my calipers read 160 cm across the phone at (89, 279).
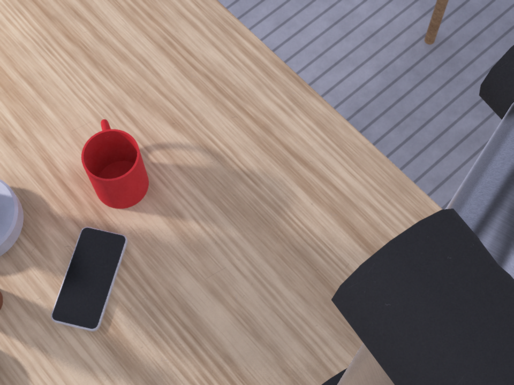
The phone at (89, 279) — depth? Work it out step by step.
160 cm can't be right, so I'll go by the picture.
Physical size ≈ 6.9 cm
Opposite edges: (66, 271), (113, 286)
Size in the image = √((113 - 66)² + (286 - 271)²) = 49 px
Focal length ≈ 790 px
Distance from the camera = focal length · physical size / size in the image = 790 · 6.9 / 49 = 111.2 cm
